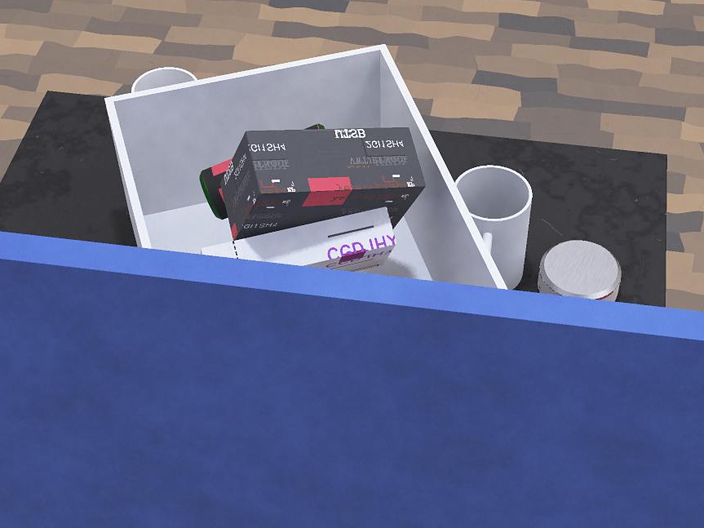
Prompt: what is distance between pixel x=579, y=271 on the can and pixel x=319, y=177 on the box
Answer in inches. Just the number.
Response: 12.6

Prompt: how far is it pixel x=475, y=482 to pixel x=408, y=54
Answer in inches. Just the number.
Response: 76.8

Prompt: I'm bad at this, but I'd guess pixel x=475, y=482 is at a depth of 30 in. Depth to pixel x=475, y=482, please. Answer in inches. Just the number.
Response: 31

